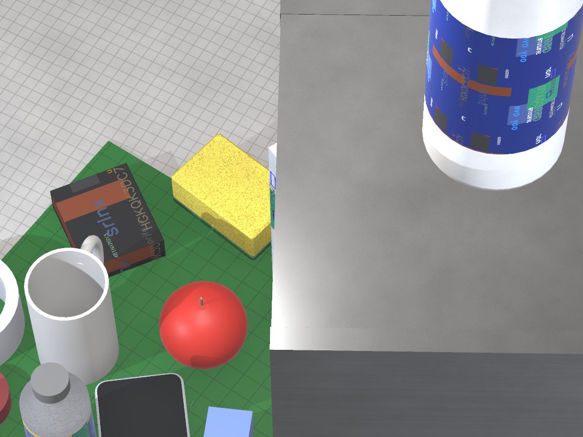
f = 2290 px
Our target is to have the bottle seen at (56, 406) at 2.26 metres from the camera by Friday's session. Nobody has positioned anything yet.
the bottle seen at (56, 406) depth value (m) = 1.8
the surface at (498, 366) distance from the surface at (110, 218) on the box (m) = 0.7
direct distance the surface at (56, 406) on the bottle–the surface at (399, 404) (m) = 0.48
